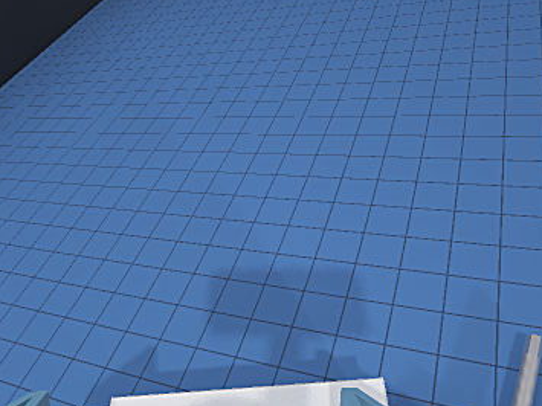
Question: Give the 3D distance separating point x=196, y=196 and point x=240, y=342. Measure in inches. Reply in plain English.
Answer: ~5 inches

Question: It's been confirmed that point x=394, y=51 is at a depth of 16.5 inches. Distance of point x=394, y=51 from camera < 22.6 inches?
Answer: yes

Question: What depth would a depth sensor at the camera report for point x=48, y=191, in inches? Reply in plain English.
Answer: The depth is 14.9 inches.

